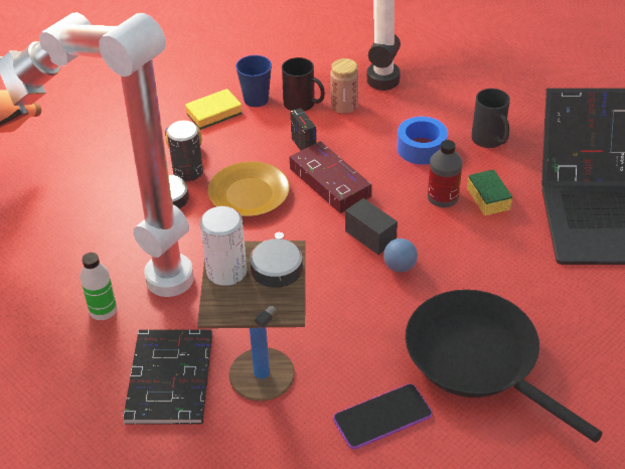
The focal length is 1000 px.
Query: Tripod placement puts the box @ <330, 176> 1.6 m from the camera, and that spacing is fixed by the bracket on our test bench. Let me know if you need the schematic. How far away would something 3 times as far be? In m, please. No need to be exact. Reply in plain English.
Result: That comes to 4.8 m.
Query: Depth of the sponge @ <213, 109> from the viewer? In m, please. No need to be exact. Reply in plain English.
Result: 1.7 m.
